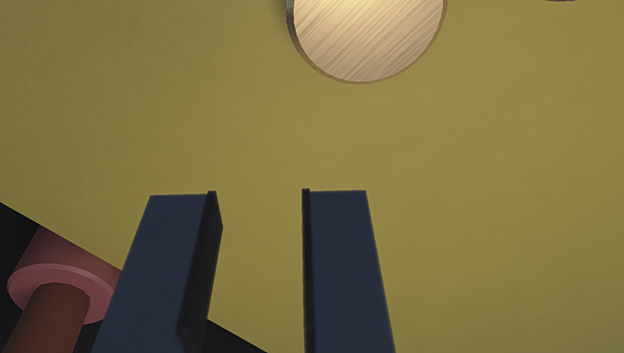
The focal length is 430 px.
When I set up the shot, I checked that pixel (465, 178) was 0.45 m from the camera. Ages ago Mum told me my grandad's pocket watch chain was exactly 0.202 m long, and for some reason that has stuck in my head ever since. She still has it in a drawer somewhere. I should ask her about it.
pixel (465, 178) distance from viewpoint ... 0.45 m
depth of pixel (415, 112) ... 0.395 m
